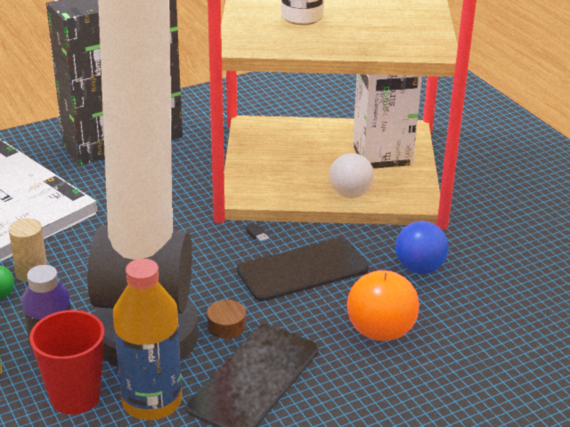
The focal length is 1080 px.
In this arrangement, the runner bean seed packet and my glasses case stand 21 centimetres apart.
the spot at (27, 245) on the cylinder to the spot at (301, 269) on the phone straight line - 32 centimetres.
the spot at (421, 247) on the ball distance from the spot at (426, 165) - 24 centimetres.
